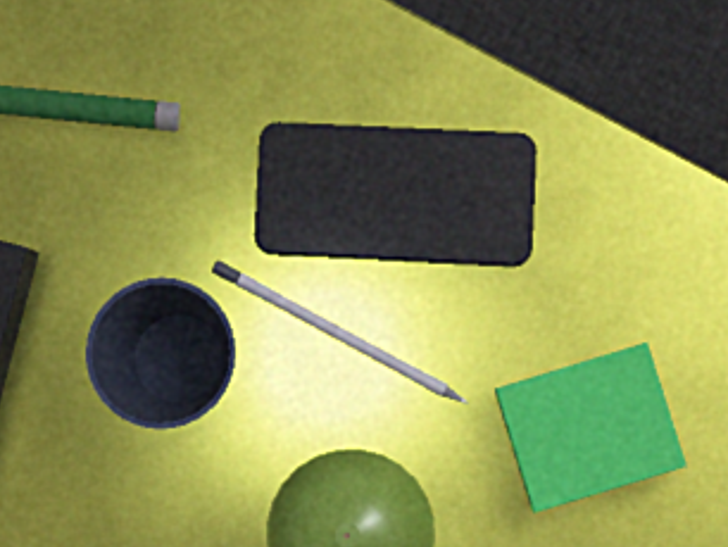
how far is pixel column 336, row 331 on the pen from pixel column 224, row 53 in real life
0.16m

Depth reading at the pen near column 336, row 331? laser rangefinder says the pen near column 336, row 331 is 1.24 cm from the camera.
1.24 cm can't be right. It looks like about 1.24m.

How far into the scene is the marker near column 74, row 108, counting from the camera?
1.25m

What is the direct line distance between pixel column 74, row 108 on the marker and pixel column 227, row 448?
0.19m

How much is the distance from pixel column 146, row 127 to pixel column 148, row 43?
0.05m

